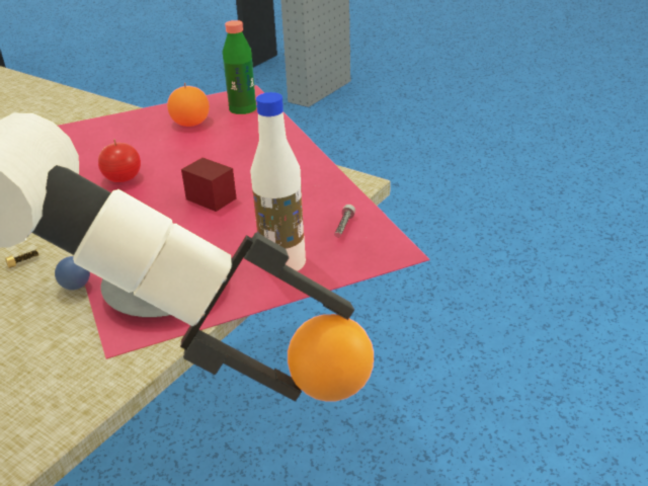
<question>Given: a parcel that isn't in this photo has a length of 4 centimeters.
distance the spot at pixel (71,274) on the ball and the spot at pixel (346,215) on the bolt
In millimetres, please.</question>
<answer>375 millimetres</answer>
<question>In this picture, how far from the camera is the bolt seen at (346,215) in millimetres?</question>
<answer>1024 millimetres</answer>
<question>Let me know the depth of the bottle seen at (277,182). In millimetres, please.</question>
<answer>859 millimetres</answer>
